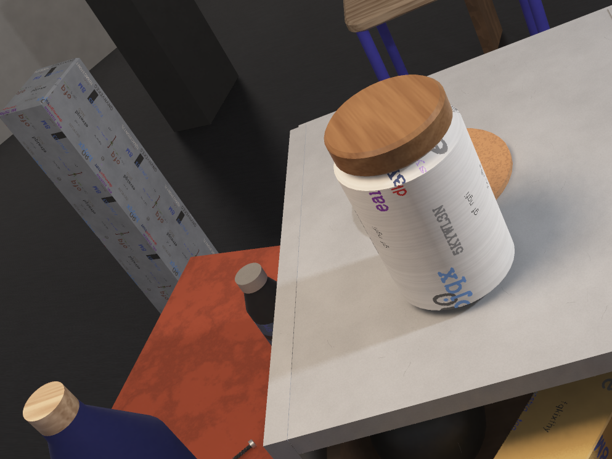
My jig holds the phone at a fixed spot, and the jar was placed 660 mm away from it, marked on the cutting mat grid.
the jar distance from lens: 660 mm
